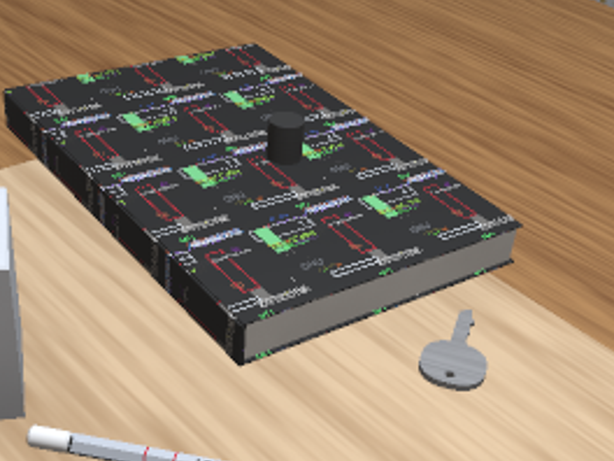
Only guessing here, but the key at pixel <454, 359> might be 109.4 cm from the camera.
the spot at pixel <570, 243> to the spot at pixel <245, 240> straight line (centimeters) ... 16.9
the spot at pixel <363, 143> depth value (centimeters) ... 52.8
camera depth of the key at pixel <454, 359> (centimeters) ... 41.4
